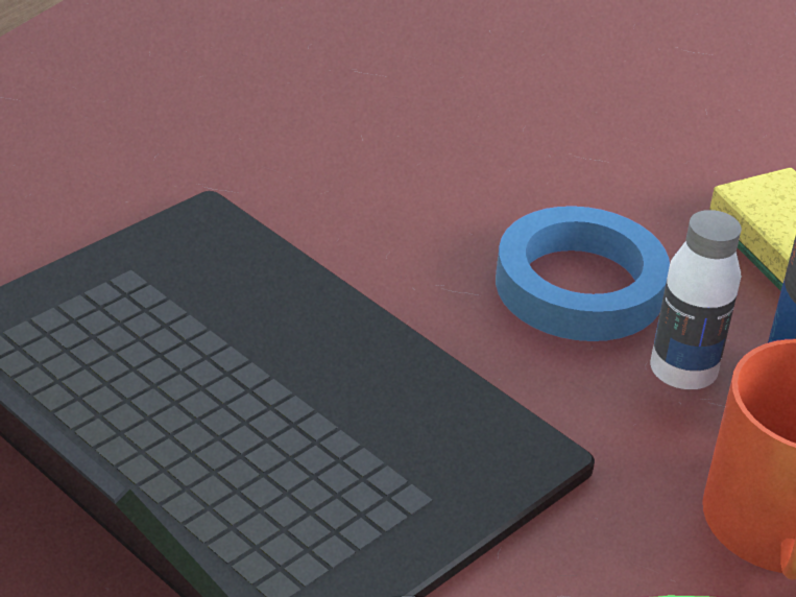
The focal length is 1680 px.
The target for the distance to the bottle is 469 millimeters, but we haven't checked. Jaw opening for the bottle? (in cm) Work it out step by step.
Distance ≈ 98.9 cm
Opposite edges: (665, 292), (733, 307)
Span in the image = √((733 − 665)² + (307 − 292)²) = 70 px
Actual span = distance × span in the image ÷ focal length = 98.9 × 70 ÷ 1680 = 4.1 cm
